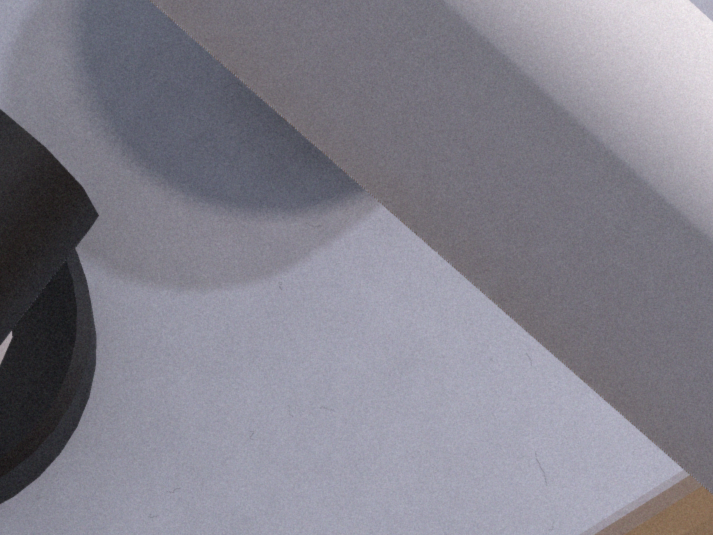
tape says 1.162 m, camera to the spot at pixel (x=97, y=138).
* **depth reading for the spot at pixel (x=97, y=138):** 1.162 m.
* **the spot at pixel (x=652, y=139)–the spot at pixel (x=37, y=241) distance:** 0.41 m.
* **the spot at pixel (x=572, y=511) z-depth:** 1.135 m.
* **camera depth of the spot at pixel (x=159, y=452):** 1.139 m.
